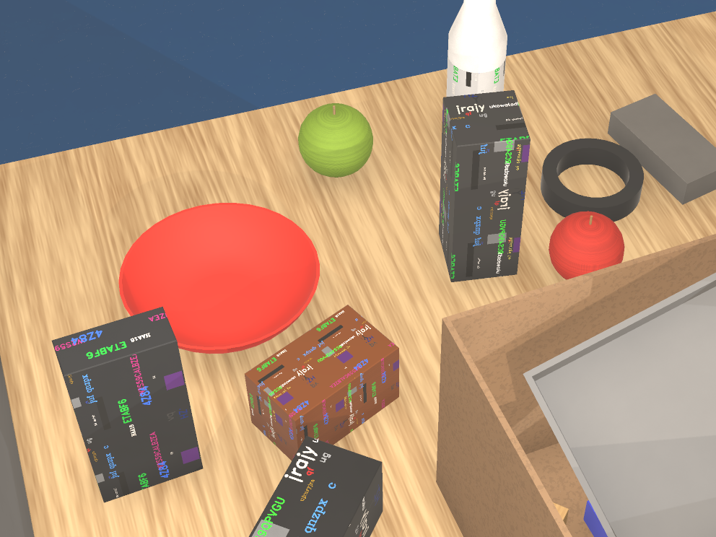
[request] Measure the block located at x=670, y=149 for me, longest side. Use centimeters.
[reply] around 13.7 centimetres
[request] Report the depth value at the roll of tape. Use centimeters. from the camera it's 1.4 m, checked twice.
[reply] 140 centimetres
